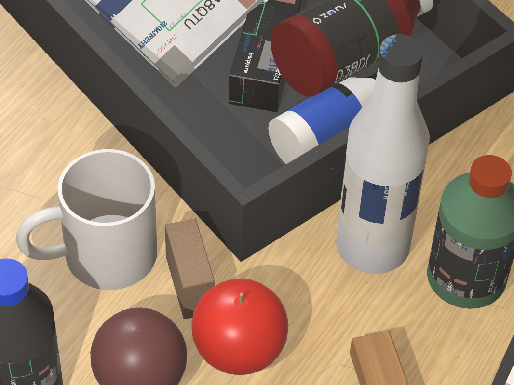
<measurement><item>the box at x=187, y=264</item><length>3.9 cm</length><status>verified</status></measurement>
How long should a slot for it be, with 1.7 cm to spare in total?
5.6 cm
